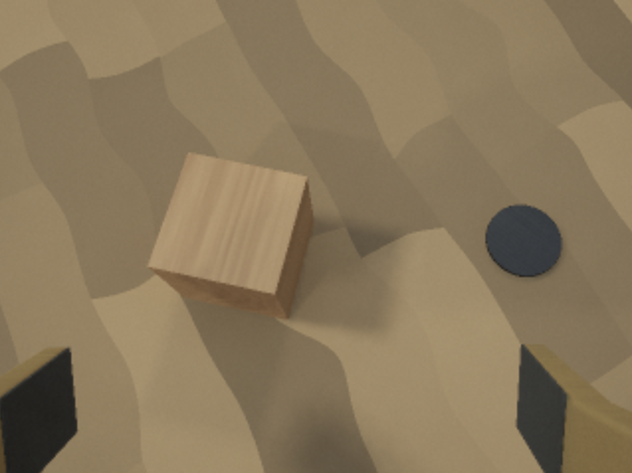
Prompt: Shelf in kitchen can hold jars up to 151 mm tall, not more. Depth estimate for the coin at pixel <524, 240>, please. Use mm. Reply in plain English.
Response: The z-distance from the camera to the coin at pixel <524, 240> is 187 mm.

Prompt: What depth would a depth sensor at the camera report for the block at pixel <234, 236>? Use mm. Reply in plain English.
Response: Along the camera's viewing axis, the block at pixel <234, 236> is 157 mm out.

